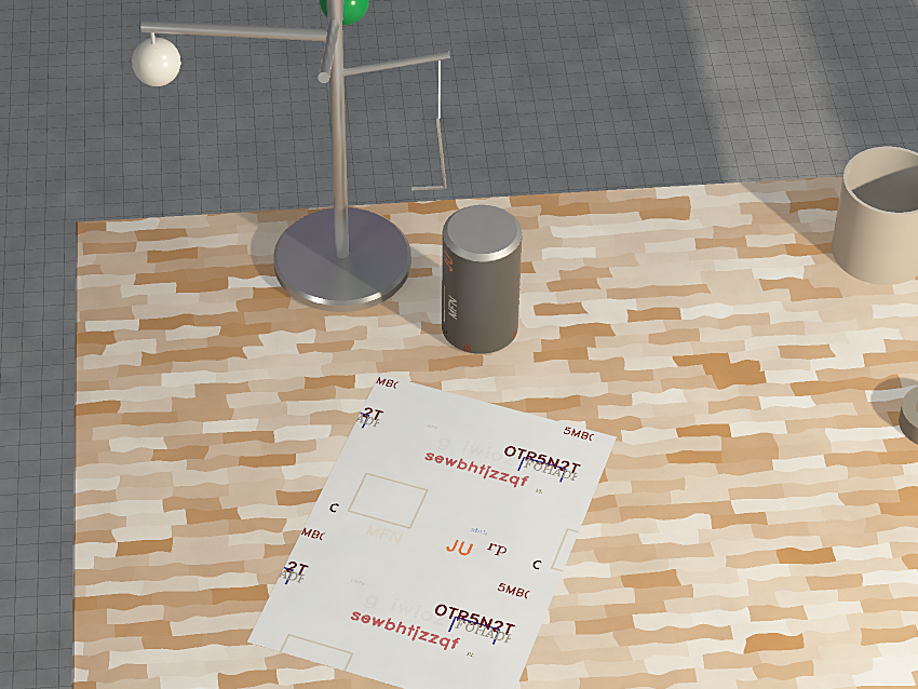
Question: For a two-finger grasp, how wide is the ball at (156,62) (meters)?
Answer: 0.04 m

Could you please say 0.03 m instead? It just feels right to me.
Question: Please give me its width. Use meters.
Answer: 0.04 m

